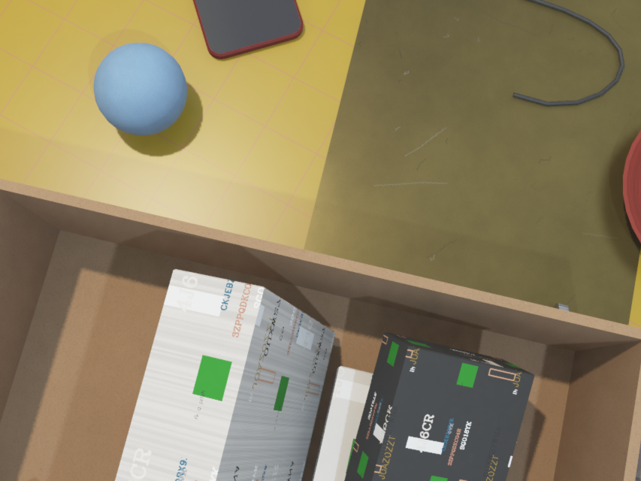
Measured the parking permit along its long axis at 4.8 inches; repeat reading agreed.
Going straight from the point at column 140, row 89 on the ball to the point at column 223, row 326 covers 8.6 inches.
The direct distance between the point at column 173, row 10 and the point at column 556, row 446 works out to 17.3 inches.
